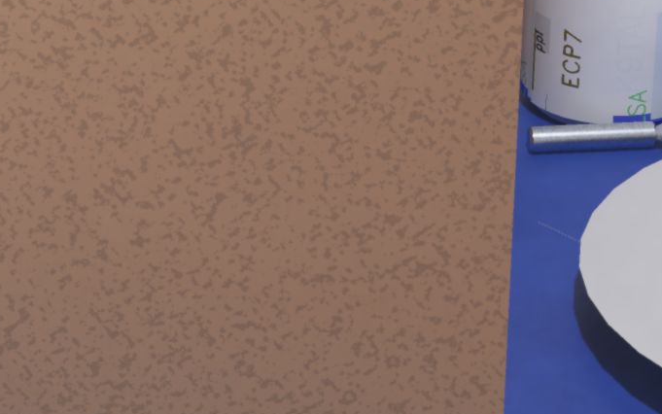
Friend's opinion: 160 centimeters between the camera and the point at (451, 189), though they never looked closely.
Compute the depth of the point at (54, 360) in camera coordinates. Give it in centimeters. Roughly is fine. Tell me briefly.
138 centimeters from the camera.
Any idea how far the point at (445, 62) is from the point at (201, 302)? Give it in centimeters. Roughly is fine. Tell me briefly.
The distance is about 12 centimeters.
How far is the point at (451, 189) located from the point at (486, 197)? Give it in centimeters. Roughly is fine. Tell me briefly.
About 1 centimeter apart.
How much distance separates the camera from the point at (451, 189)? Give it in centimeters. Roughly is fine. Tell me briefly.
It's about 135 centimeters away.
